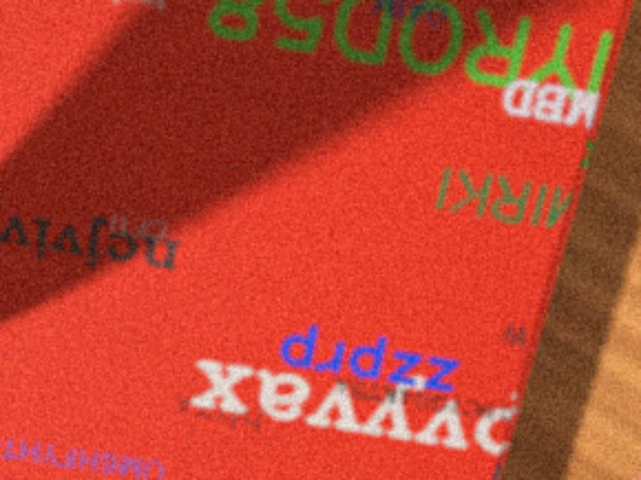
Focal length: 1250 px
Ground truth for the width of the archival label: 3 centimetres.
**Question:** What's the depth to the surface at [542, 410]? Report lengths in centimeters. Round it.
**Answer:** 17

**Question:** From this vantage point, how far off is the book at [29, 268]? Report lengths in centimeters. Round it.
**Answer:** 12

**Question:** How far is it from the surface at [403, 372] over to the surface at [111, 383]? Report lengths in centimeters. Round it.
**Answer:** 3

